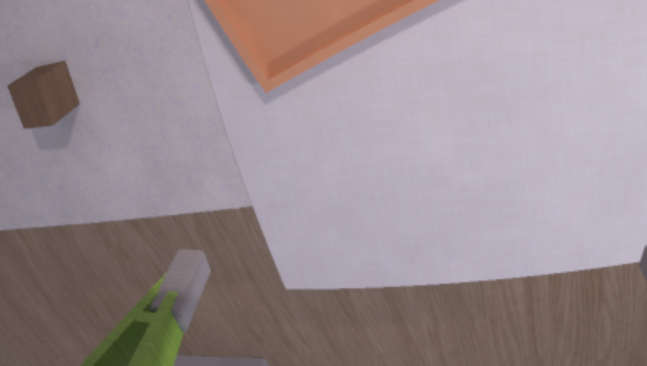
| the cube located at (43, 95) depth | 0.332m |
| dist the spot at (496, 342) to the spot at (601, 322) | 0.36m |
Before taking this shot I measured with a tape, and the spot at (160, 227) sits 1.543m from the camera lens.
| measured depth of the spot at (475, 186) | 0.335m |
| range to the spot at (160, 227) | 1.543m |
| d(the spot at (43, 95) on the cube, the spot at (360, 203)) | 0.252m |
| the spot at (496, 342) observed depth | 1.545m |
